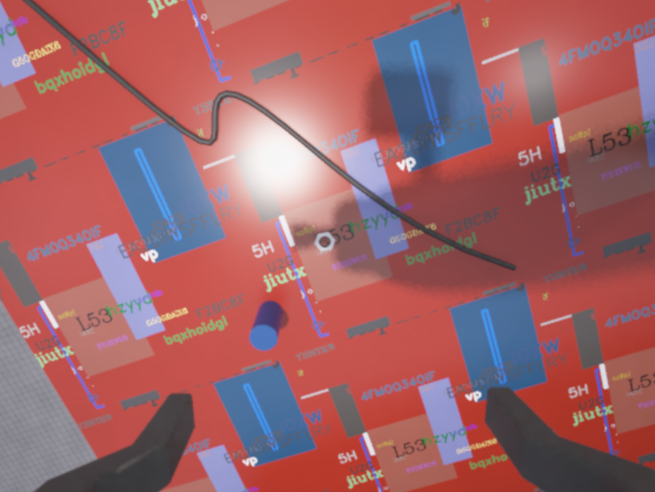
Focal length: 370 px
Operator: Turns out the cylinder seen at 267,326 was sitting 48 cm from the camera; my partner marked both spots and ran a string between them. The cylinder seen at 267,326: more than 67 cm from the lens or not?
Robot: no
